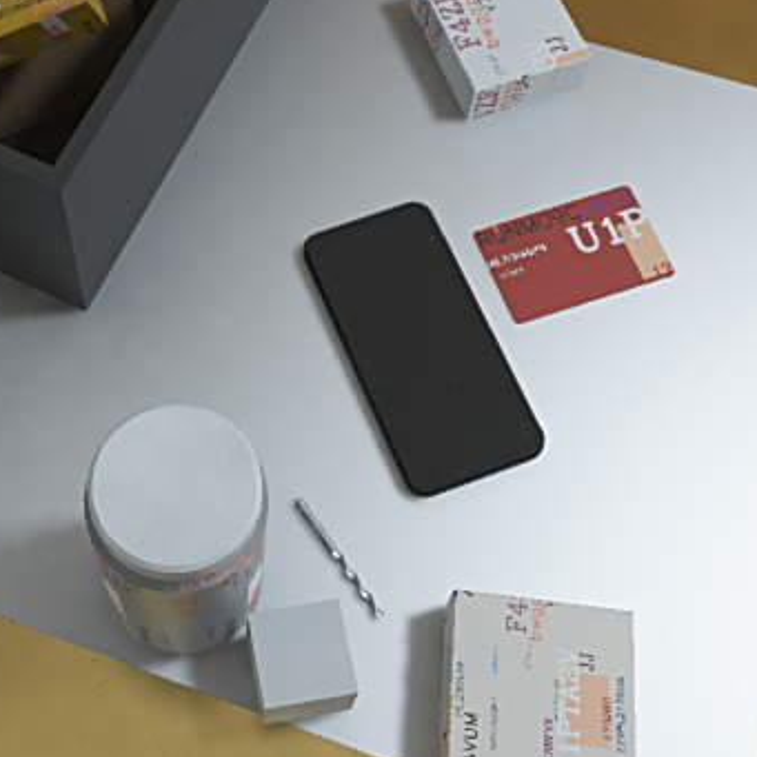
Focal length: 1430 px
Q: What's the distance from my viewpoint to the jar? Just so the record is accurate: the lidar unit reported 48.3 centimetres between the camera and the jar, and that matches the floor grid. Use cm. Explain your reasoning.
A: Depth ≈ 48.3 cm, as given
So the depth is 48.3 cm.
